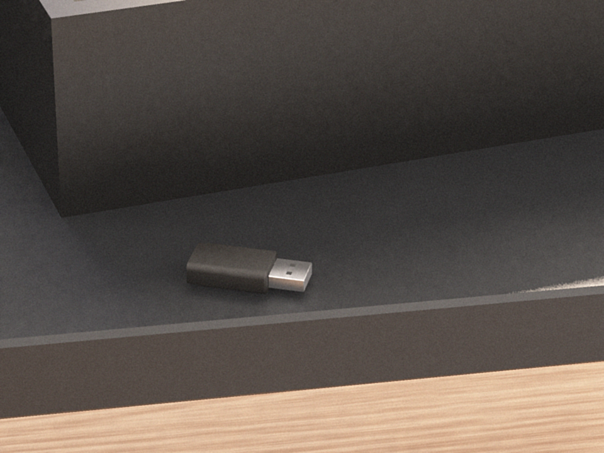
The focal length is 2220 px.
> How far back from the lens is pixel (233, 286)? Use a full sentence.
The scene depth at pixel (233, 286) is 0.72 m.
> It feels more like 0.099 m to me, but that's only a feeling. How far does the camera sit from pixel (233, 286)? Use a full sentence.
The depth of pixel (233, 286) is 0.72 m.
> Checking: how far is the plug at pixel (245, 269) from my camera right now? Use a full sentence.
Relative to the camera, the plug at pixel (245, 269) sits at a depth of 0.718 m.
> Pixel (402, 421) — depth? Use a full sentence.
The depth of pixel (402, 421) is 1.965 m.
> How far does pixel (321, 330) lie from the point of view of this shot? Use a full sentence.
In camera coordinates, pixel (321, 330) has a depth of 0.714 m.
